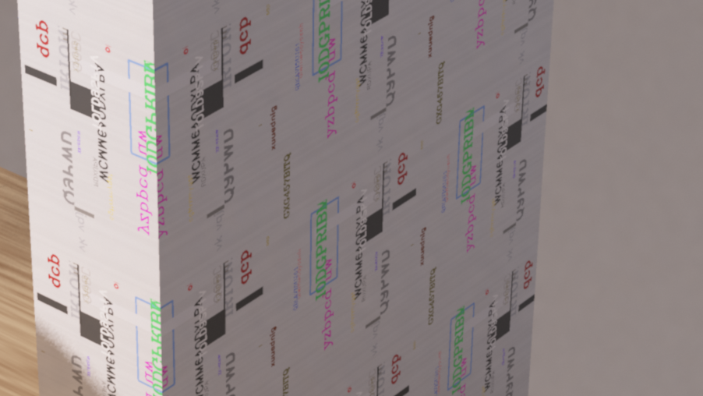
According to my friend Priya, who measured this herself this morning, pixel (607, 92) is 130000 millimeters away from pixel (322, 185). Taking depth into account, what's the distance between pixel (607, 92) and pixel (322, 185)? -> Roughly 1851 millimeters. The 130000 millimeters figure must have the wrong number or unit.
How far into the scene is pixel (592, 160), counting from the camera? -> Around 2517 millimeters.
